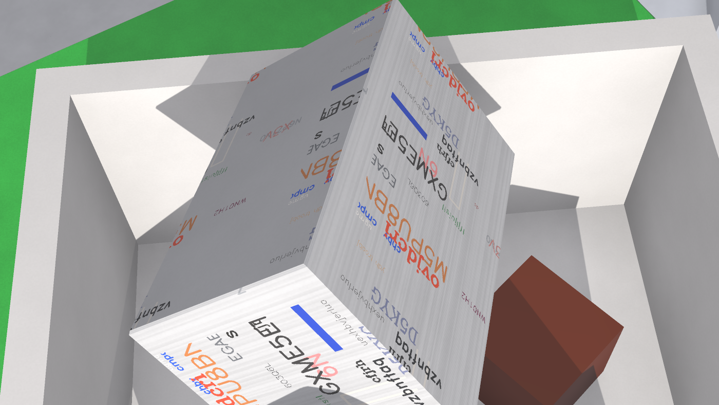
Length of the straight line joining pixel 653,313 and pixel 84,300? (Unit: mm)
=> roughly 245 mm
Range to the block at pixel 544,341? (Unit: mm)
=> roughly 398 mm
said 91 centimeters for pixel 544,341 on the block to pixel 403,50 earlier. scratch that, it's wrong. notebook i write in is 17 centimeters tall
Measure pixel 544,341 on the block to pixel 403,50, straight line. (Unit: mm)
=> roughly 135 mm
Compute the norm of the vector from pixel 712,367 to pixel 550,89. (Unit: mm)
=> roughly 123 mm
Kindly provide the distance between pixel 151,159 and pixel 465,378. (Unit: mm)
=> roughly 183 mm
